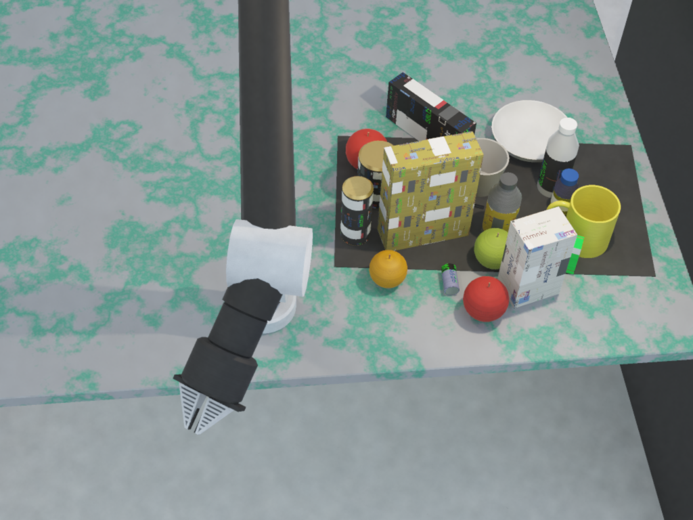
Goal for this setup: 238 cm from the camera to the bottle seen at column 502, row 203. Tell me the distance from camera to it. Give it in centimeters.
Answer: approximately 196 cm
